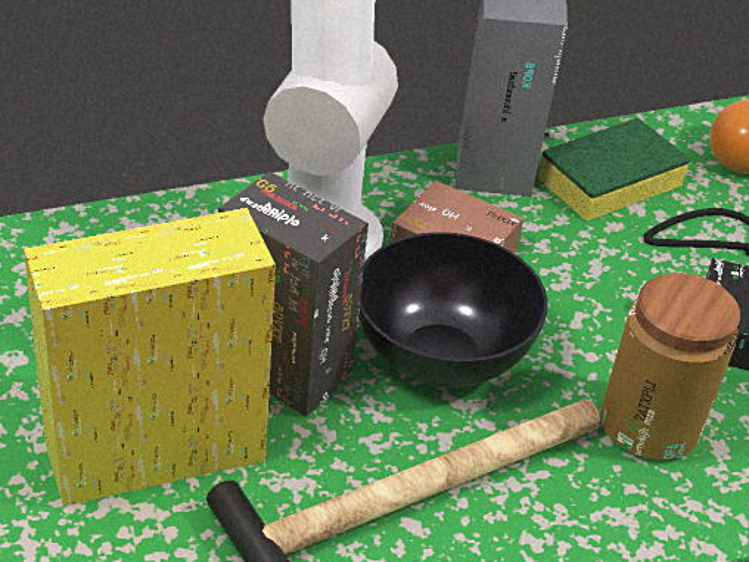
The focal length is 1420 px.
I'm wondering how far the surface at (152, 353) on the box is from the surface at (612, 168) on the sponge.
54.6 centimetres.
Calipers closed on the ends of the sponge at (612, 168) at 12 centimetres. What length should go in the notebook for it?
12 centimetres.
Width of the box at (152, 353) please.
16 centimetres.
